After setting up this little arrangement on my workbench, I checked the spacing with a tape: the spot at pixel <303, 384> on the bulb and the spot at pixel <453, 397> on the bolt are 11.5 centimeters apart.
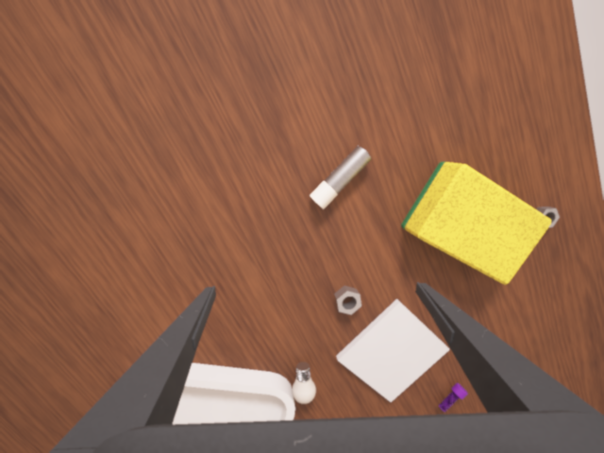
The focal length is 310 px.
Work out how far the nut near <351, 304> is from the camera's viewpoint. Approx. 19.5 centimeters
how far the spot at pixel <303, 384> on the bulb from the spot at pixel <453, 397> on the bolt 11.5 centimeters
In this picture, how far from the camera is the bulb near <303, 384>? Approx. 19.6 centimeters
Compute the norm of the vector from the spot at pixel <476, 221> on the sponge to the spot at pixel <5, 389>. Approx. 28.9 centimeters
